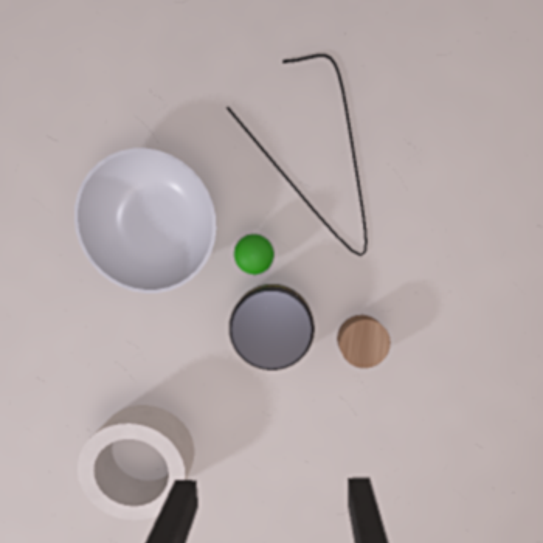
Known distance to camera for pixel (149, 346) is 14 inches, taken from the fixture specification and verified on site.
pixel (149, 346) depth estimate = 14 inches
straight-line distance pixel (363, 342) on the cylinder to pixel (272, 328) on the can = 2.8 inches
